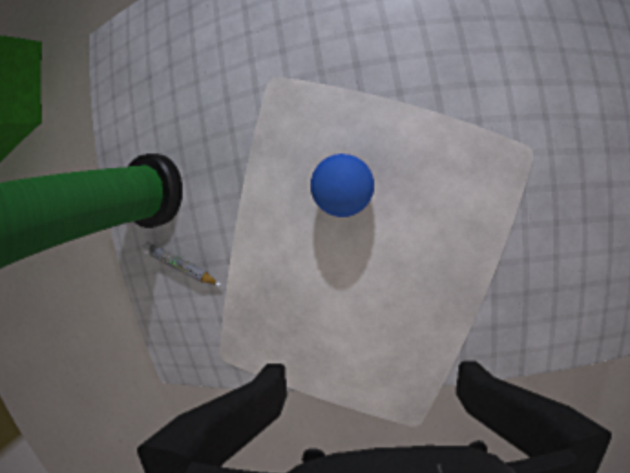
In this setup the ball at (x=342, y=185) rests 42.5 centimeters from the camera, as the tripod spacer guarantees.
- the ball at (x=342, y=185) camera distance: 42.5 centimeters.
